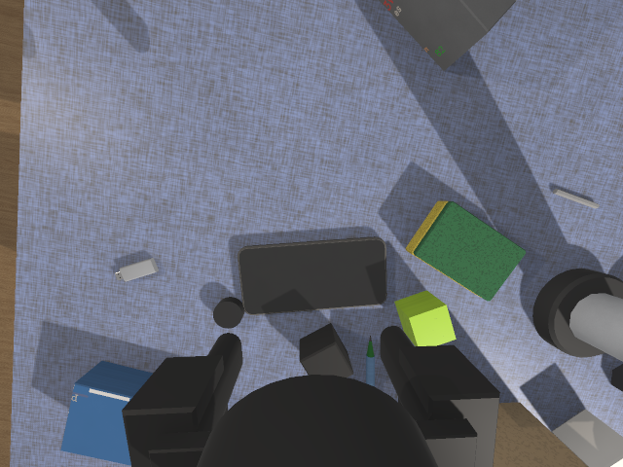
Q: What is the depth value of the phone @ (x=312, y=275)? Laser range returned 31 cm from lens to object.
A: 31 cm
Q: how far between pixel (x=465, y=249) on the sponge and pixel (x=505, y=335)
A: 16 cm
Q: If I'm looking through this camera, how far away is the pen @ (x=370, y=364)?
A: 33 cm
